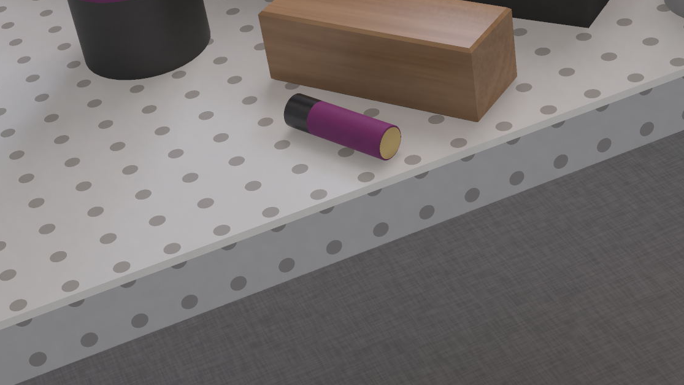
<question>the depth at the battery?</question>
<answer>21.3 inches</answer>
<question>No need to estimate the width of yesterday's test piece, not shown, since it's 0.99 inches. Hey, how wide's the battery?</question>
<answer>0.5 inches</answer>
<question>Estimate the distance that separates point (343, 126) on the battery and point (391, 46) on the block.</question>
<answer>1.5 inches</answer>
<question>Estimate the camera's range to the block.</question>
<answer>21.7 inches</answer>
